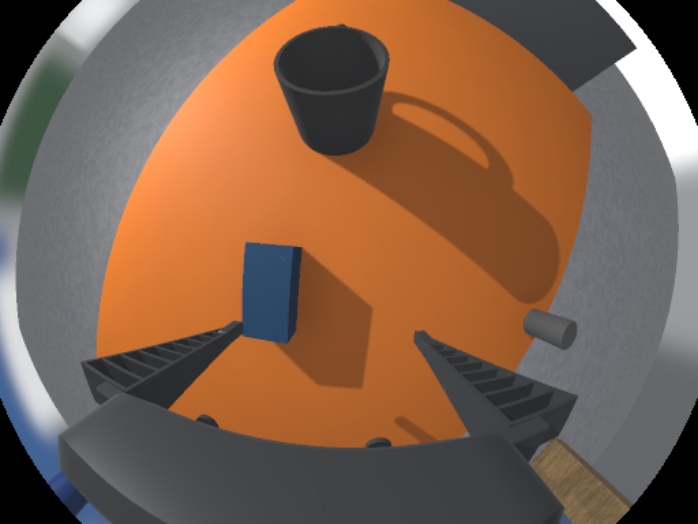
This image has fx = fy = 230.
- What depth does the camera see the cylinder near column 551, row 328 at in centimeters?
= 15.4
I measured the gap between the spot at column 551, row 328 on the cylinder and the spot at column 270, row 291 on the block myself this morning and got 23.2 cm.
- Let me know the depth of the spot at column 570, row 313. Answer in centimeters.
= 76.7
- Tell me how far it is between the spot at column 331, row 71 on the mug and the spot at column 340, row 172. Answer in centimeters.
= 8.6
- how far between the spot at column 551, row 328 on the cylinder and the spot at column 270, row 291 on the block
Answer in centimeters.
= 23.2
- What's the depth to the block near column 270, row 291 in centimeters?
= 15
